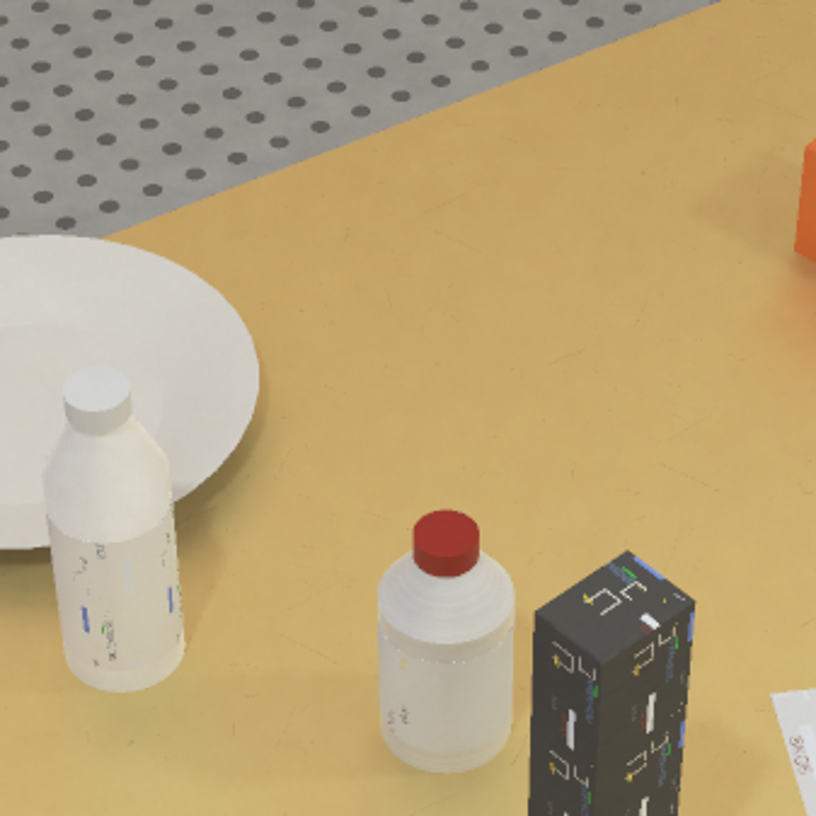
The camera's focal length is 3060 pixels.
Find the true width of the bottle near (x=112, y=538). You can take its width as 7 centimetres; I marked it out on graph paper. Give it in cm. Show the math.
Actual span ≈ 7.0 cm (your figure)
So the width is 7.0 cm.
